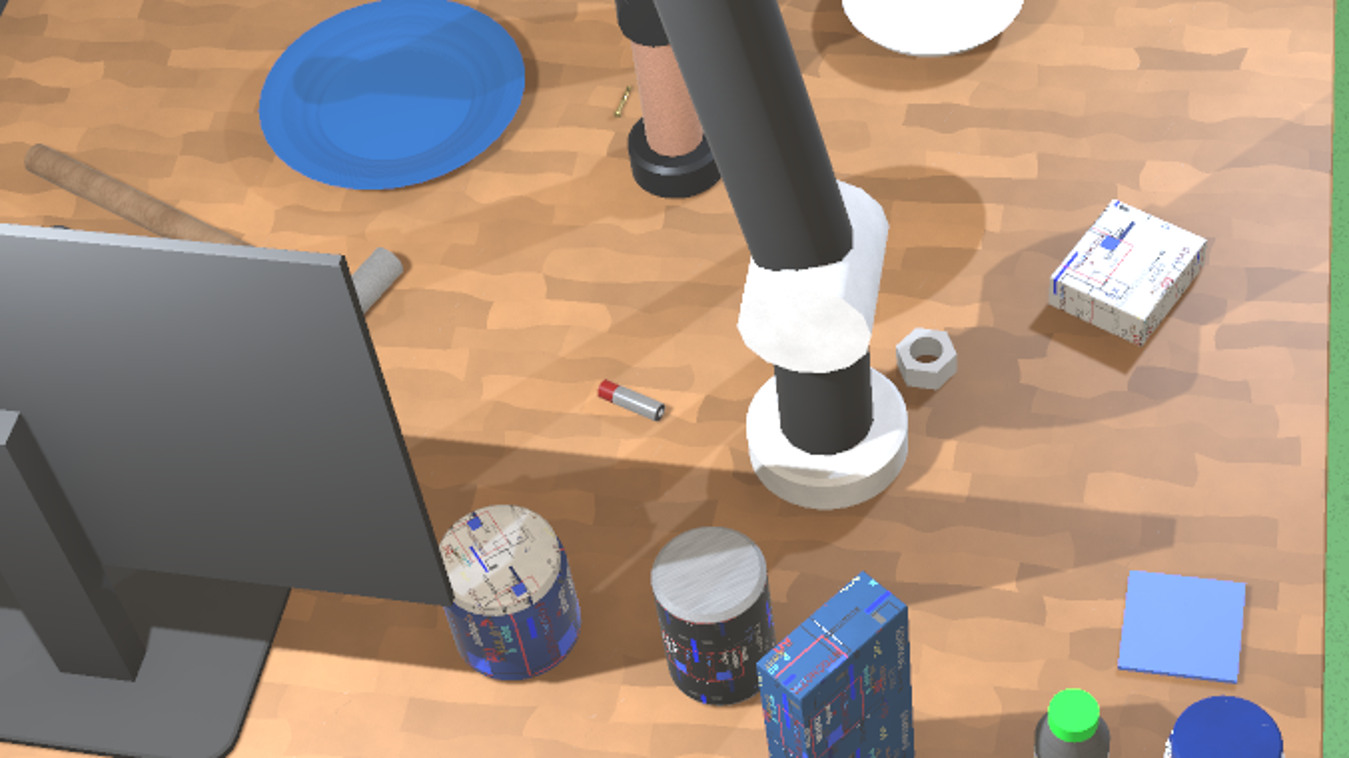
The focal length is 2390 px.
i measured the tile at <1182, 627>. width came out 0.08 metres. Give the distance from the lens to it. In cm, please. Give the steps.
True size = 8.0 cm (as stated)
Opposite edges: (1123, 619), (1240, 633)
Size in pixels = √((1240 - 1123)² + (633 - 619)²) = 118 px
Distance from the camera = focal length · true size / size in pixels = 2390 · 8.0 / 118 = 162.0 cm
